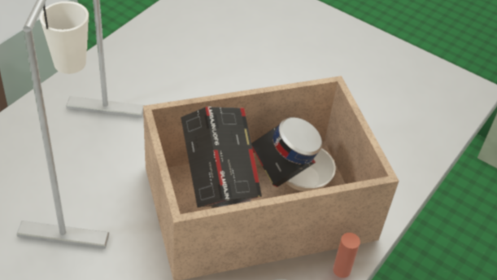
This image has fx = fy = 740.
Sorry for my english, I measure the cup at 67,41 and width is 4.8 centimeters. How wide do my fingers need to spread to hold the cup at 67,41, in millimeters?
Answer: 48 mm.
